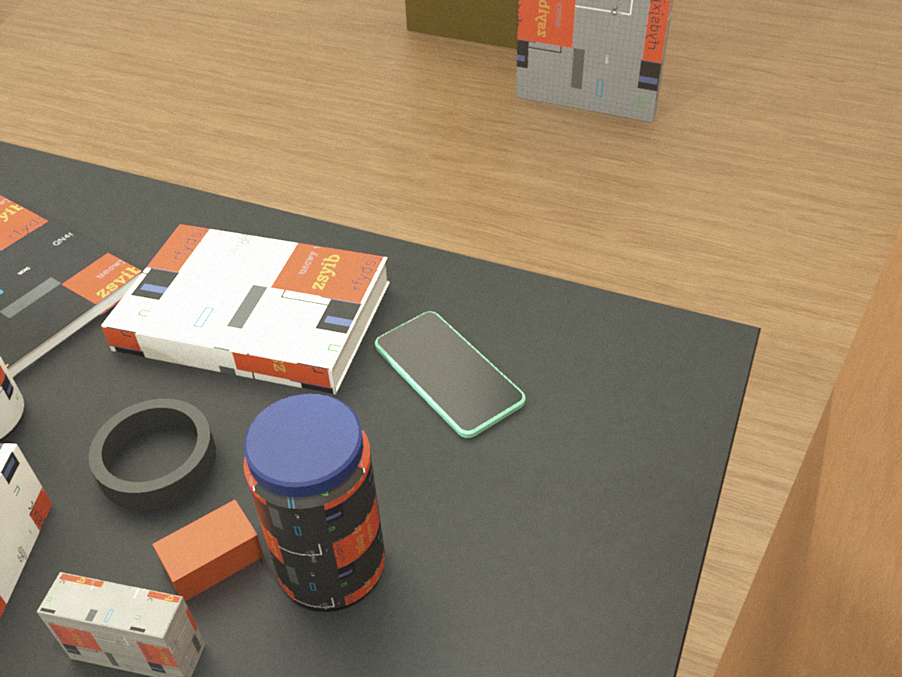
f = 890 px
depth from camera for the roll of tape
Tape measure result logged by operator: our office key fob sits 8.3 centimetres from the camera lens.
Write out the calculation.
Physical size ≈ 9.3 cm
Opposite edges: (95, 476), (211, 432)
Size in pixels = √((211 - 95)² + (476 - 432)²) = 124 px
Depth = focal length · physical size / size in pixels = 890 · 9.3 / 124 = 66.8 cm
